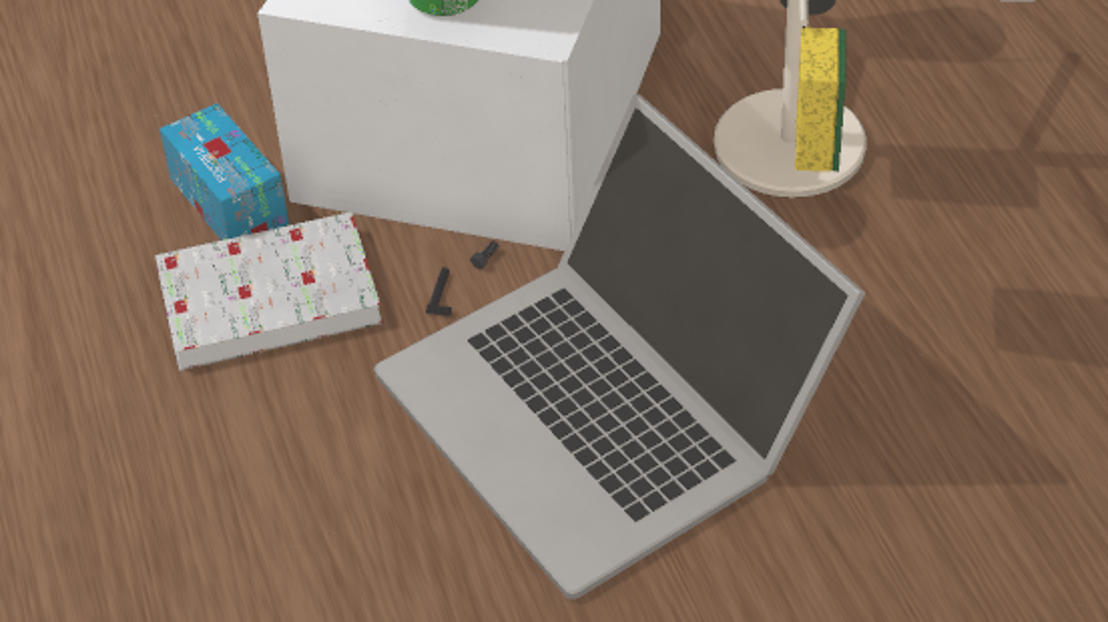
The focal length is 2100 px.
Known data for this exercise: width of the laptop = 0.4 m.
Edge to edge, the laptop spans 0.4 m.
